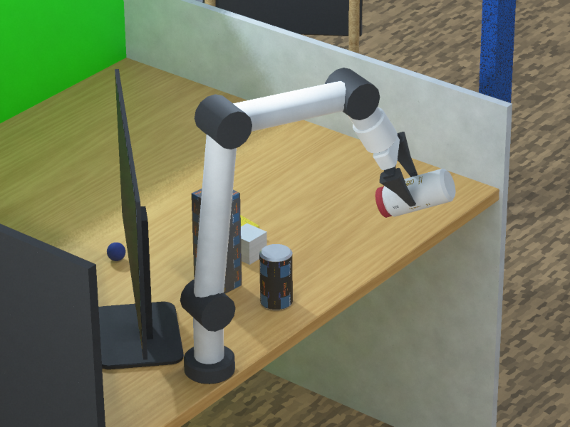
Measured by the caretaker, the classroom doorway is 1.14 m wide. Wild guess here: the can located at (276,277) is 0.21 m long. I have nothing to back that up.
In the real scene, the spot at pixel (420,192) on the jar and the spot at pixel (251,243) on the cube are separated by 0.44 m, point to point.
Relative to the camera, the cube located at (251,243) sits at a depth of 4.57 m.
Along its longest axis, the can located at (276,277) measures 0.13 m.
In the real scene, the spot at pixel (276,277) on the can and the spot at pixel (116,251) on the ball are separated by 0.39 m, point to point.
